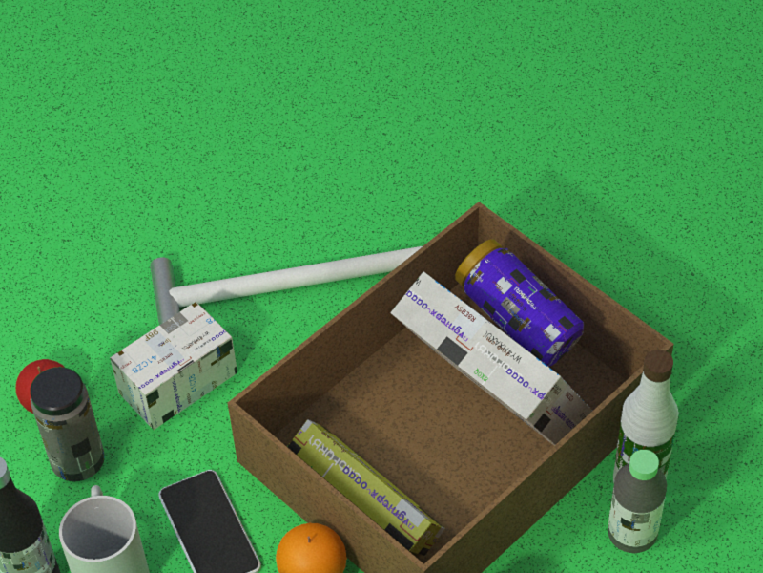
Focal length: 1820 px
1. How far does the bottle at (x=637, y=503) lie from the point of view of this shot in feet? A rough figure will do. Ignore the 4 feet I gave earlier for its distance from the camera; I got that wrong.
Roughly 6 feet from the viewpoint.
